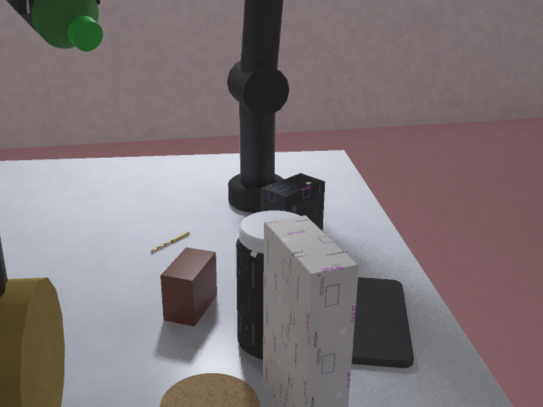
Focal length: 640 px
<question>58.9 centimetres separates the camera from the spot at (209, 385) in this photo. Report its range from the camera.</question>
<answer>58.9 centimetres</answer>
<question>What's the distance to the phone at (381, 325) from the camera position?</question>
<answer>67.5 centimetres</answer>
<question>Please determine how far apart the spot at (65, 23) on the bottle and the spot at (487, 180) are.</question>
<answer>308.9 centimetres</answer>
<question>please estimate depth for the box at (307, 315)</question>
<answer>47.7 centimetres</answer>
